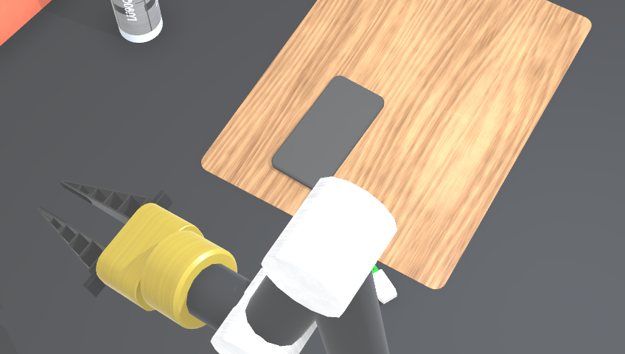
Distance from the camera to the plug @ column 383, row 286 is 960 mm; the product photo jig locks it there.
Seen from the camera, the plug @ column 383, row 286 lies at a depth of 960 mm.
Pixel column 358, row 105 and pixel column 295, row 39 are 107 mm apart.
